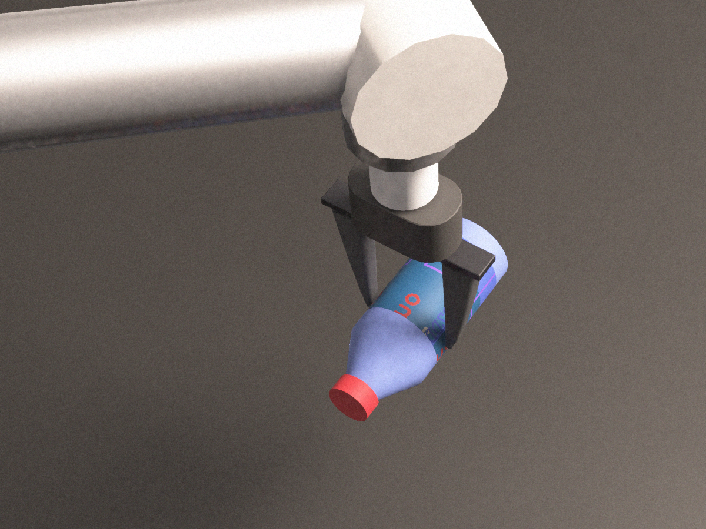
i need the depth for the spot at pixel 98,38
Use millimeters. around 759 mm
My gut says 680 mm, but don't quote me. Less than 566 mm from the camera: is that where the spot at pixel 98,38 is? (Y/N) N
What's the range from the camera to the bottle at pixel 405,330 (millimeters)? around 1021 mm
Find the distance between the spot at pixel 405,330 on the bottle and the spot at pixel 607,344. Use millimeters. around 356 mm
